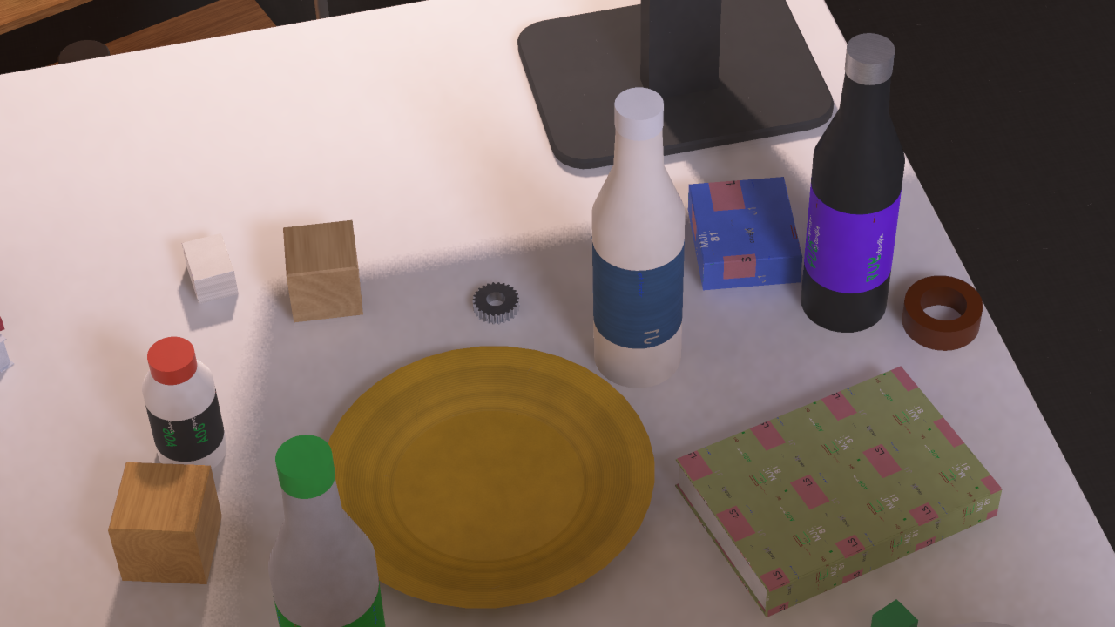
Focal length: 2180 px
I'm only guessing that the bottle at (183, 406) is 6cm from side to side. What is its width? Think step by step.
Distance from the camera: about 139.9 cm
Opposite edges: (147, 412), (217, 396)
Apparent size = sqrt((217 - 147)^2 + (412 - 396)^2) = 72 px
Physical size = distance from the camera * apparent size / focal length = 139.9 * 72 / 2180 = 4.6 cm
